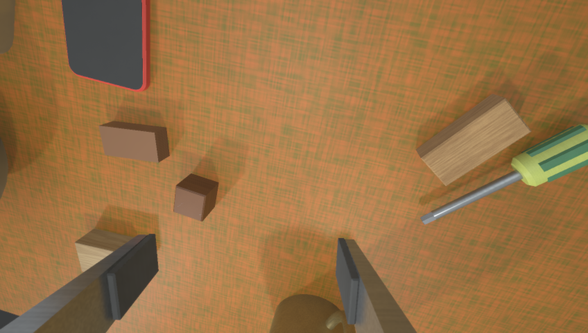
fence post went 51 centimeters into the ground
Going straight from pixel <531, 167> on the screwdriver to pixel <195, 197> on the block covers 25 centimeters.
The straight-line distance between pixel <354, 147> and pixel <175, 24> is 17 centimeters.
